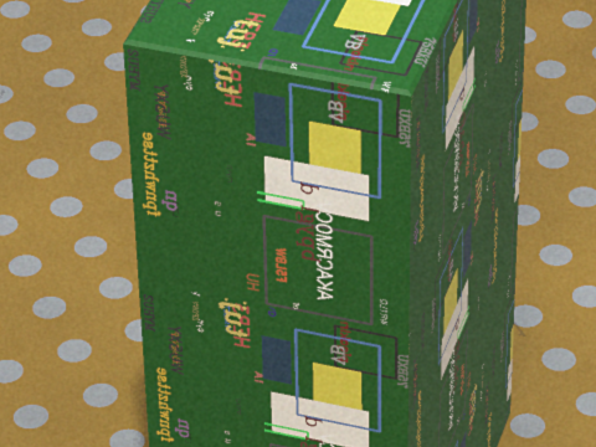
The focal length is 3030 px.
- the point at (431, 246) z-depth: 63 cm
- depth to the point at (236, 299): 63.4 cm
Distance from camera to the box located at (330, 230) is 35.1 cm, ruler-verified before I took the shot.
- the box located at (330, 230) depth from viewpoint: 35.1 cm
